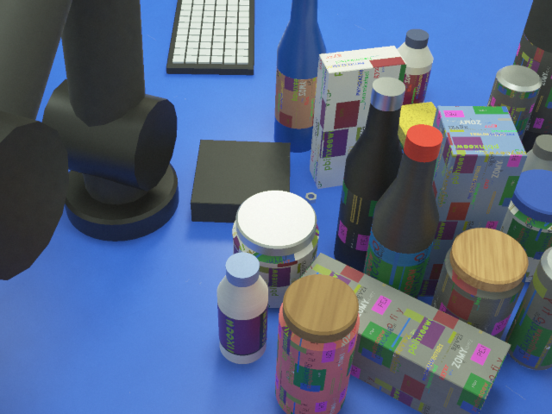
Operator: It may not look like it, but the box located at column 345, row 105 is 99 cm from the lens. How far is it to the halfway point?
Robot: It works out to 49.5 cm.
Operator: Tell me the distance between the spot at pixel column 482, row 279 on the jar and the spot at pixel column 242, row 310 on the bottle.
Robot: 26.7 cm
